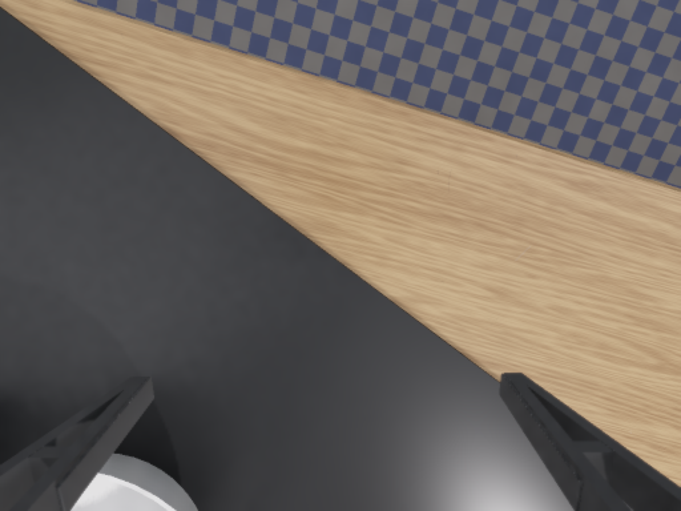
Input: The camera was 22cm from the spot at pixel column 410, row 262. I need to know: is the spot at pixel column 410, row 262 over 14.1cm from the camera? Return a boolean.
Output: true
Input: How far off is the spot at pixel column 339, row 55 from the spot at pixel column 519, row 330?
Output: about 67.7cm
